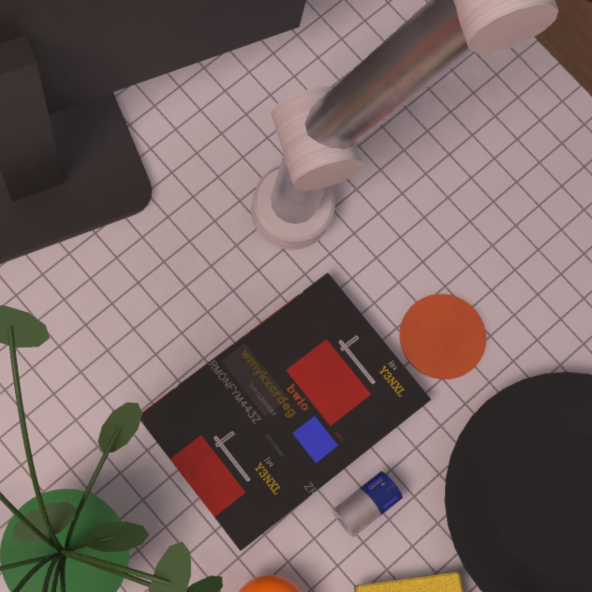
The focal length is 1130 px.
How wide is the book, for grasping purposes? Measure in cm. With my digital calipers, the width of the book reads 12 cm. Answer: 12 centimetres
